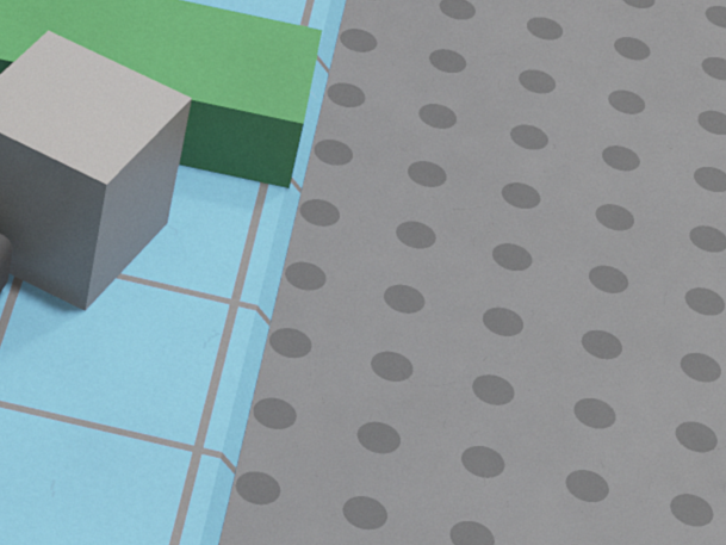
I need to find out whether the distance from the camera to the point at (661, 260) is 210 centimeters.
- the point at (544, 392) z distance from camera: 159.7 centimeters
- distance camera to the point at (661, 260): 169.9 centimeters
